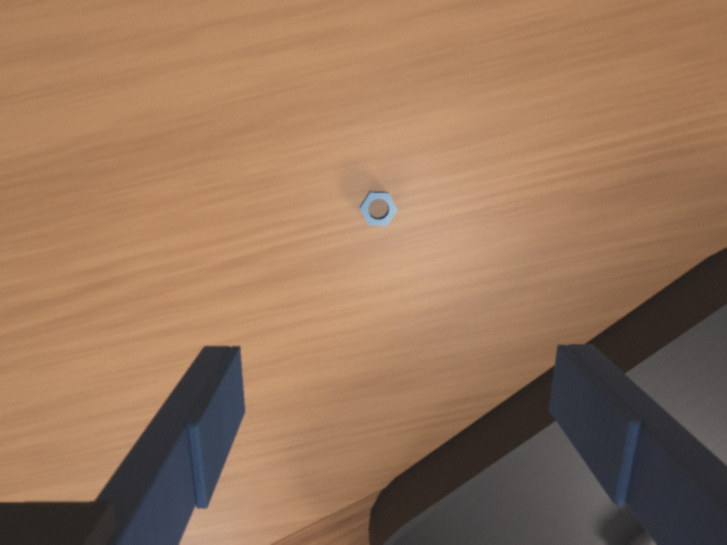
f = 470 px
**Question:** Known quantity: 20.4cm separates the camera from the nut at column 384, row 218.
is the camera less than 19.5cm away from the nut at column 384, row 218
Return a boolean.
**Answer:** False

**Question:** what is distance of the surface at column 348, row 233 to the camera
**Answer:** 21.3cm

